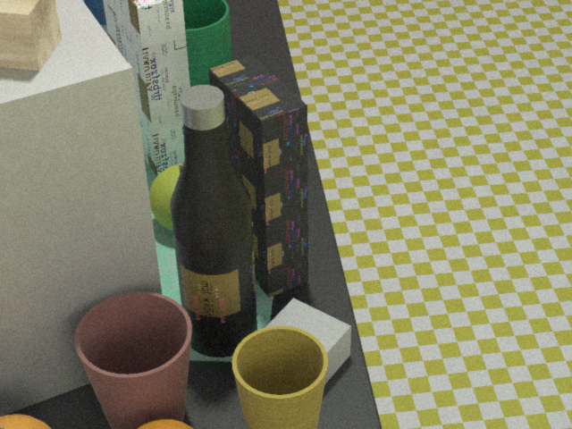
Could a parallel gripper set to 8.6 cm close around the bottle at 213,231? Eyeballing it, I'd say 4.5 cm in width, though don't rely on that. yes
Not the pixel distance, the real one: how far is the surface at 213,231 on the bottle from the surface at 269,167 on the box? 7.9 cm
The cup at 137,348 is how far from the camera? 80.1 cm
